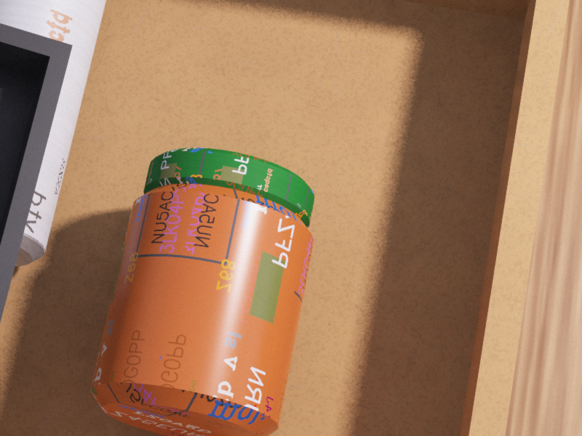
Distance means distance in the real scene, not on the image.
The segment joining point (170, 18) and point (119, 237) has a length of 0.103 meters.
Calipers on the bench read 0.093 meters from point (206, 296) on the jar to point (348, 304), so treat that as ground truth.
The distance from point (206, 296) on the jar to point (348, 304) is 0.093 meters.
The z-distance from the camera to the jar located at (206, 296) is 0.626 meters.
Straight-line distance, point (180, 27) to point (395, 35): 0.095 meters.
